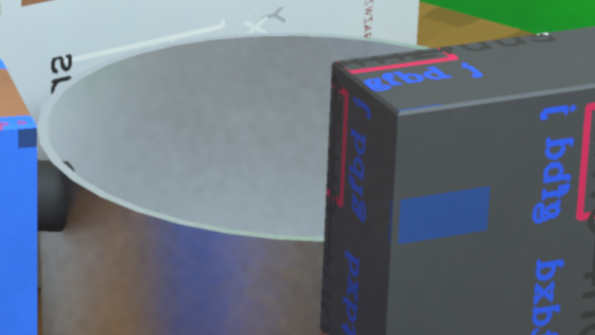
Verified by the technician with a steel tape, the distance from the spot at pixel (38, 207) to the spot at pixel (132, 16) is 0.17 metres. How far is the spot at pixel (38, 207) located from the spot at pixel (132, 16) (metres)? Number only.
0.17
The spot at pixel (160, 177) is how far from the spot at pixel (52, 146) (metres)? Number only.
0.08
